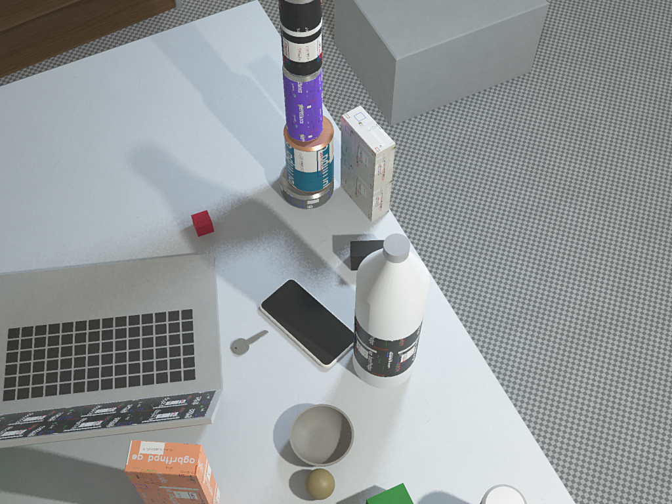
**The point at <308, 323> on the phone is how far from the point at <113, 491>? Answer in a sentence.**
The distance from the point at <308, 323> on the phone to the point at <113, 491> is 13.8 in.

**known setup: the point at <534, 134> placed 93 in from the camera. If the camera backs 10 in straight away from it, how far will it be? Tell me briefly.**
It works out to 103 in.

